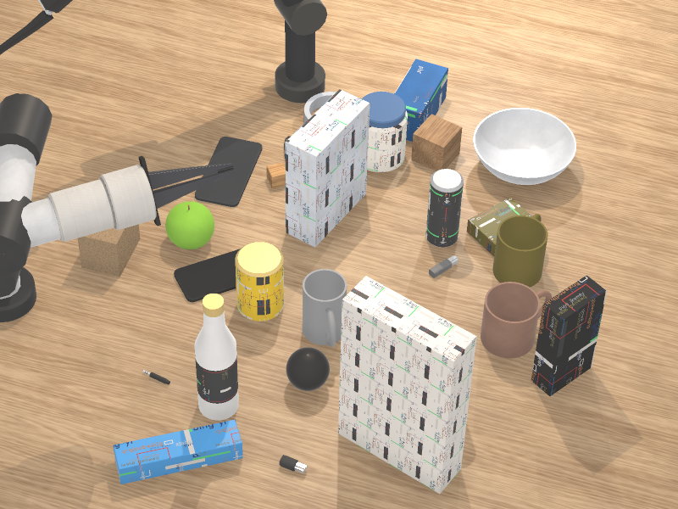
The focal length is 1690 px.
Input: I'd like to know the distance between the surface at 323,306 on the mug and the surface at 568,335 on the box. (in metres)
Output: 0.37
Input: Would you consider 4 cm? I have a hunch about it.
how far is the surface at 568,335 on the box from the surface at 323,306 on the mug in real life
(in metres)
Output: 0.37
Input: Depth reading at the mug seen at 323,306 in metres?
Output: 2.54
